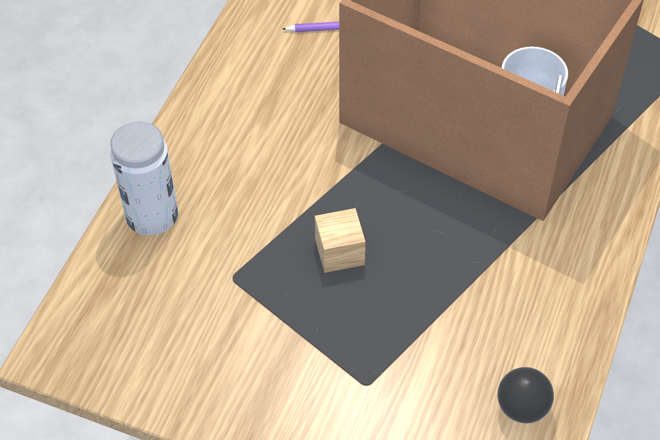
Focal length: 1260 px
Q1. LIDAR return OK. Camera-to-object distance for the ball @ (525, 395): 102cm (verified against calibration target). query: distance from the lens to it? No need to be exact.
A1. The range from the camera to the ball @ (525, 395) is 102cm.

